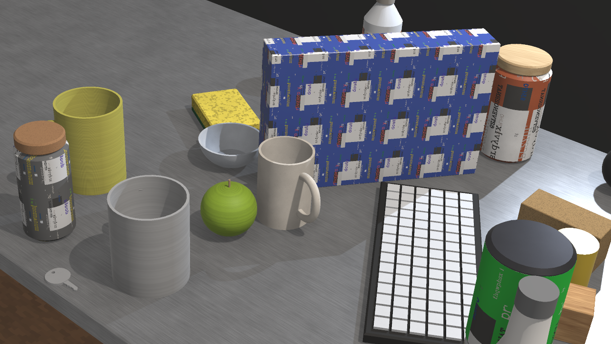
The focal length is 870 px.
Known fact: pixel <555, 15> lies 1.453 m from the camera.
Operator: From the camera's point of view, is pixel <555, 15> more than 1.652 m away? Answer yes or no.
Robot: No.
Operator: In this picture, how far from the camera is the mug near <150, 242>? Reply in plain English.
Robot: 0.931 m from the camera.
